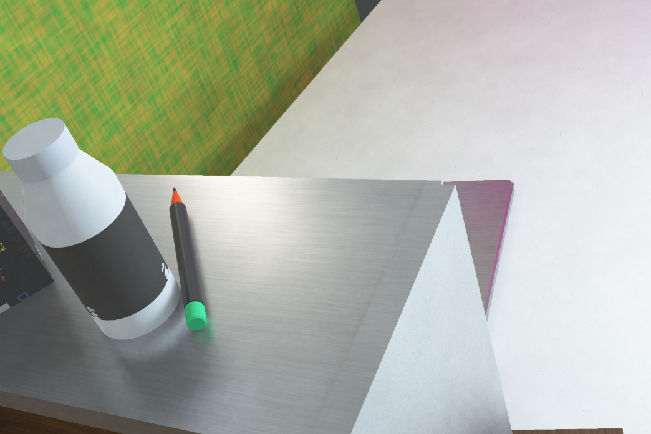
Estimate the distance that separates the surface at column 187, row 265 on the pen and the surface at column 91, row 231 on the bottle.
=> about 69 mm
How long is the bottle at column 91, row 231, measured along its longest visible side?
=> about 116 mm
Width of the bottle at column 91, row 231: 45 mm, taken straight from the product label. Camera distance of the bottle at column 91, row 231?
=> about 368 mm
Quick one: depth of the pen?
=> about 424 mm
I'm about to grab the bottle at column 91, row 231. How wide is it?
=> 45 mm
